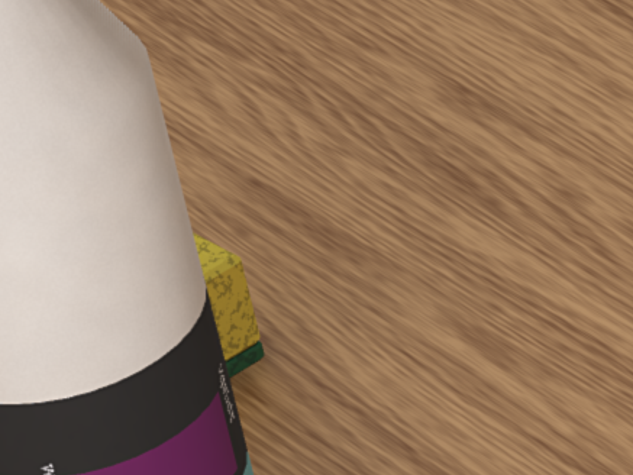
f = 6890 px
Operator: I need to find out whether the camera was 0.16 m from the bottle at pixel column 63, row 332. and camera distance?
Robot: 1.96 m
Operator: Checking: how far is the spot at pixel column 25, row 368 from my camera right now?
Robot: 1.97 m
